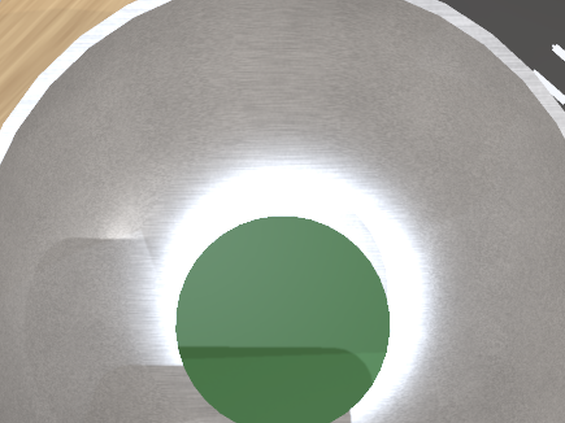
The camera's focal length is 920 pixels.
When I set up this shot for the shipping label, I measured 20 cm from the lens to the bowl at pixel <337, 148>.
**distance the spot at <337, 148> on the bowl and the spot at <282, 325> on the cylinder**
It comes to 5.6 cm.

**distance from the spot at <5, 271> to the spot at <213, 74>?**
Straight line: 5.7 cm.

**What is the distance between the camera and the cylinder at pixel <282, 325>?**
Depth: 15.6 cm.

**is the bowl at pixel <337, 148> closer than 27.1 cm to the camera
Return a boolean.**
true

